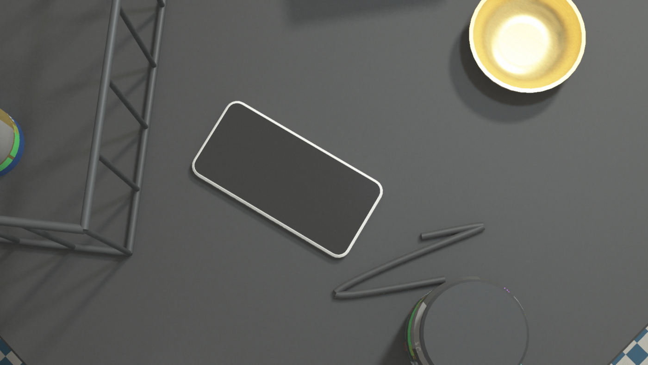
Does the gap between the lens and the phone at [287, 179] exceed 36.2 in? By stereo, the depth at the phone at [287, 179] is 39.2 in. Yes.
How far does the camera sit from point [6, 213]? ~39.4 in.
